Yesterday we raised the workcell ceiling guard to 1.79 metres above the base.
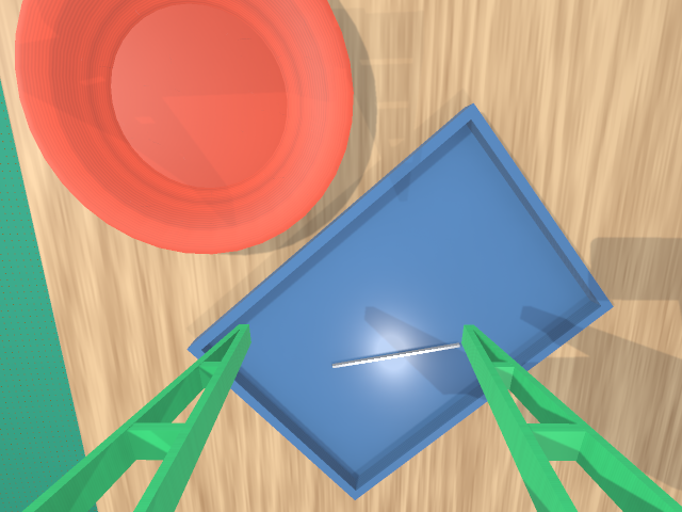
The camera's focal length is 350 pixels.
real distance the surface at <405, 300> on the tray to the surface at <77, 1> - 0.226 metres.
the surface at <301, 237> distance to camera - 0.212 metres.
